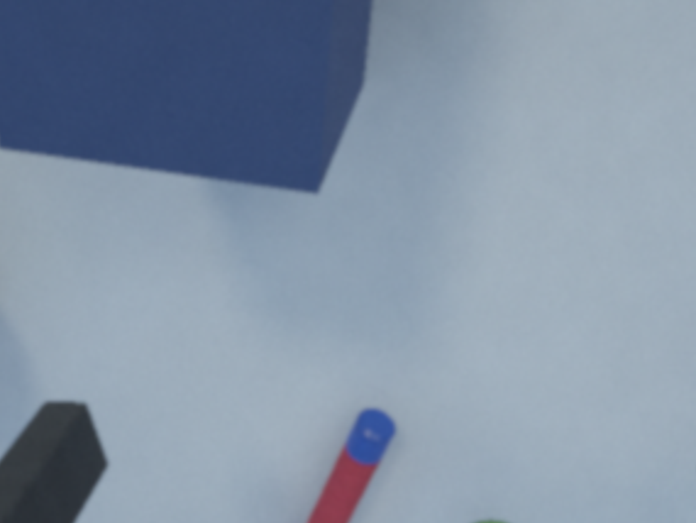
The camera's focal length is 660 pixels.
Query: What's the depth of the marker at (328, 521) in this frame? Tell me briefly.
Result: The marker at (328, 521) sits about 193 mm away.
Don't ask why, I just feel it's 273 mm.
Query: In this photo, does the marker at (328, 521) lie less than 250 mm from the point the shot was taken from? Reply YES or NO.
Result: YES
